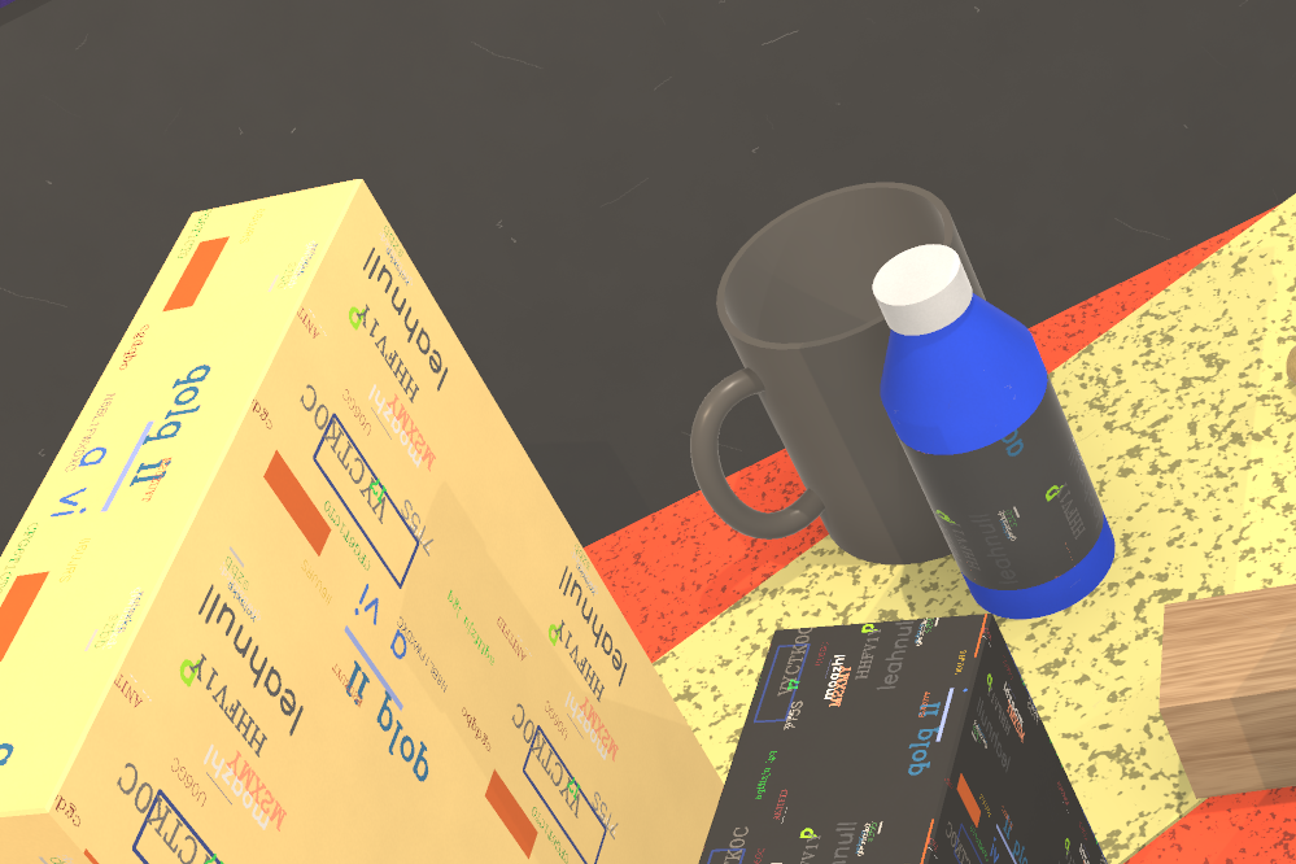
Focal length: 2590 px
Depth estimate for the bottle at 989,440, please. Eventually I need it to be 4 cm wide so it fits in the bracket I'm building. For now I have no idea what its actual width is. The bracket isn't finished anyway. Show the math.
True size ≈ 5.4 cm
Edge pixels: (909, 461), (1058, 399)
Apparent size = √((1058 − 909)² + (461 − 399)²) = 161 px
Distance = focal length × true size / apparent size = 2590 × 5.4 / 161 = 86.9 cm
